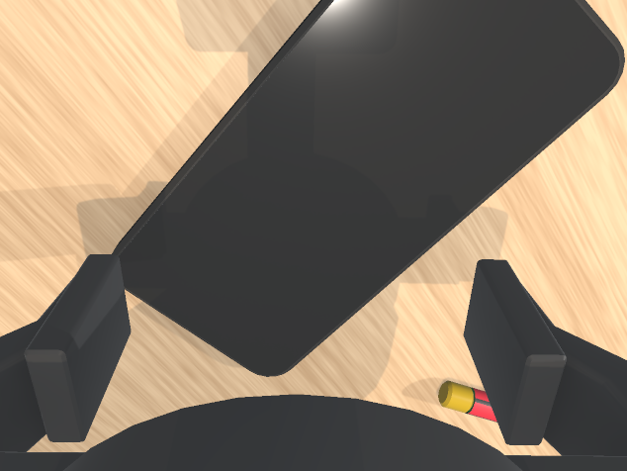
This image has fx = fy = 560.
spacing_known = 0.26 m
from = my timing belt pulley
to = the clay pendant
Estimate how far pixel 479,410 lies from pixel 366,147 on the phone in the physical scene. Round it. 0.1 m
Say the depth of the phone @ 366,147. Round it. 0.15 m
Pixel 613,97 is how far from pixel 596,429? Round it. 0.1 m
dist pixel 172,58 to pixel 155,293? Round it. 0.07 m
